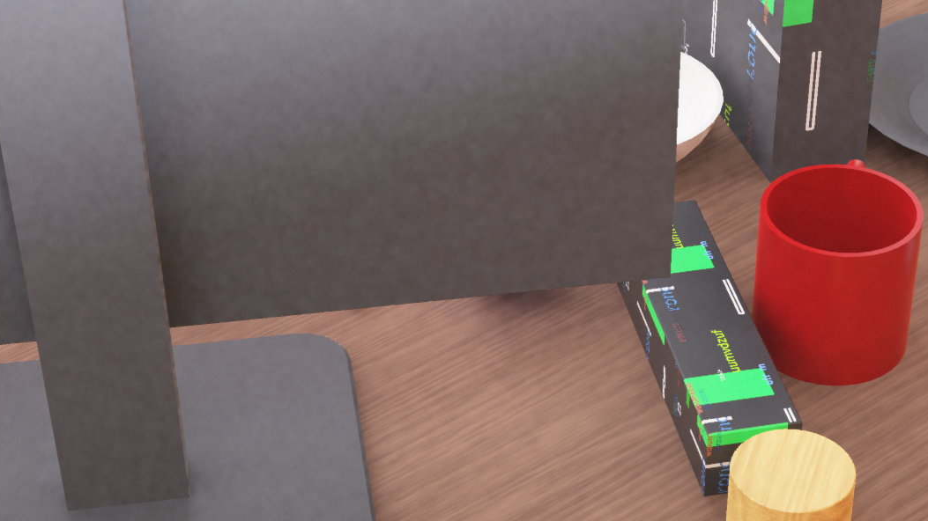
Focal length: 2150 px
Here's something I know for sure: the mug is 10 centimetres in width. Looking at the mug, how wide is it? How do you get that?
Actual size = 10.0 cm, as given
So the width is 10.0 cm.
